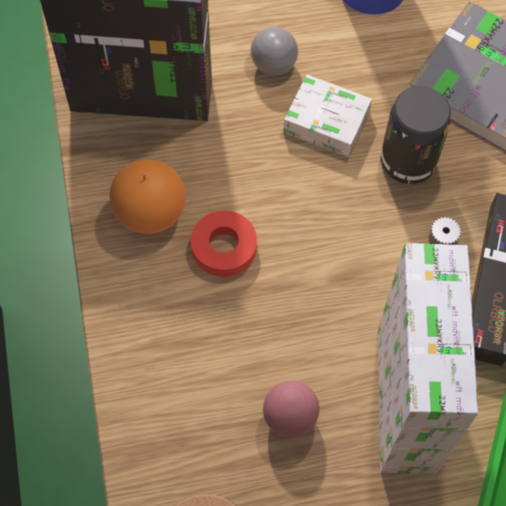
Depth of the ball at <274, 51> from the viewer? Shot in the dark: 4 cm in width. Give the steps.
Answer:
Actual size ≈ 5.5 cm
Endpoints: (250, 51), (298, 51)
Apparent size = 298 - 250 = 48 px
Focal length ≈ 1030 px
Depth = focal length * actual size / apparent size = 1030 * 5.5 / 48 = 118.0 cm
